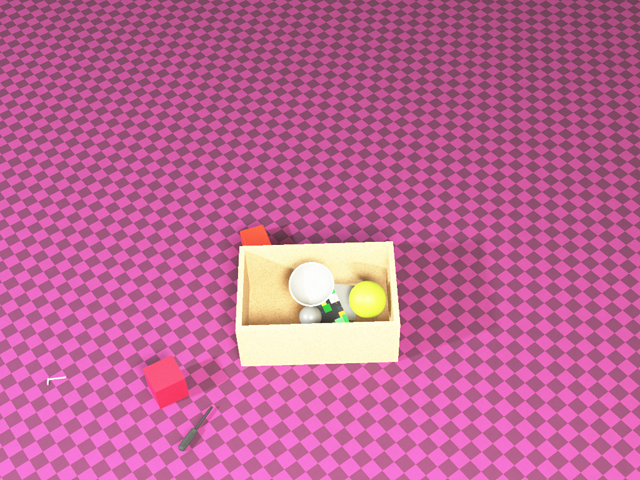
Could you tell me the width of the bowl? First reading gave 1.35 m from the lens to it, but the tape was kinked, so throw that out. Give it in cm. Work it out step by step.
Depth ≈ 180.5 cm
Edges: (289, 284), (334, 284)
Span in the image = 334 − 289 = 45 px
Focal length ≈ 950 px
Actual span = depth × span in the image / focal length = 180.5 × 45 / 950 = 8.6 cm
